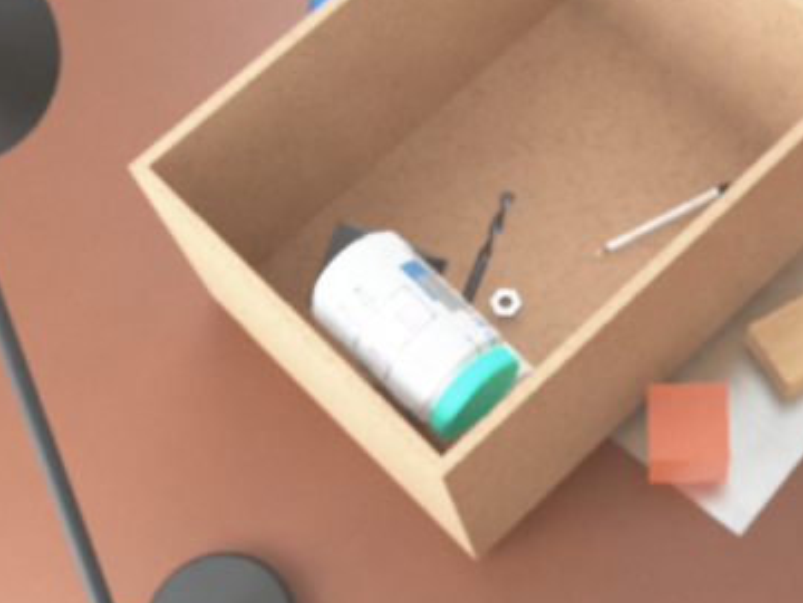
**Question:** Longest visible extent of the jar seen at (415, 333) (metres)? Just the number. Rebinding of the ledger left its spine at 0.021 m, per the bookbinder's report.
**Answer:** 0.135

